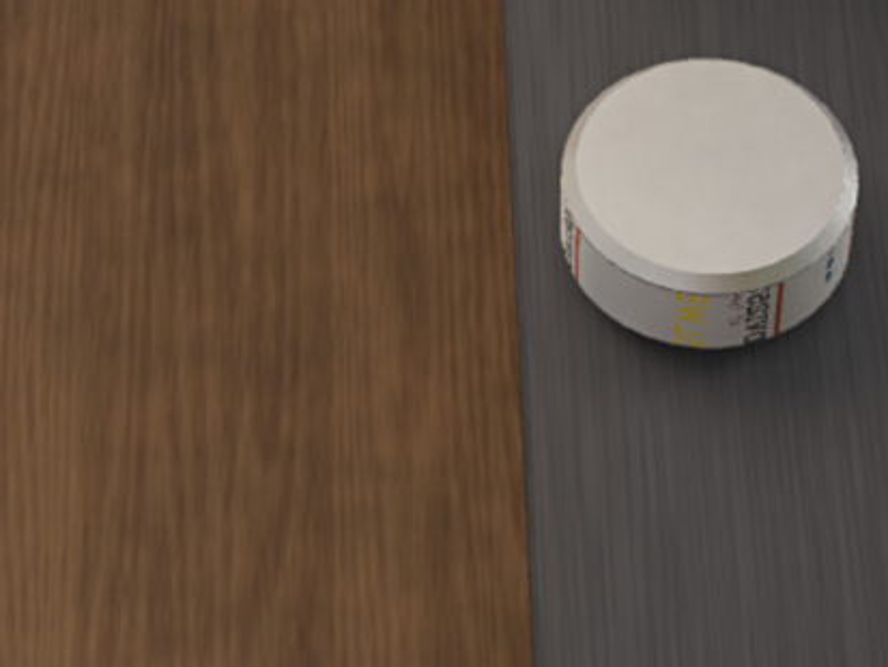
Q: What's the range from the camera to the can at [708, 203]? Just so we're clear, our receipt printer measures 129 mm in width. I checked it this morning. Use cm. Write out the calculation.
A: Real size ≈ 8.3 cm
Edges: (562, 203), (854, 203)
Apparent size = 854 - 562 = 292 px
Focal length ≈ 3470 px
Distance = focal length × real size / apparent size = 3470 × 8.3 / 292 = 98.6 cm
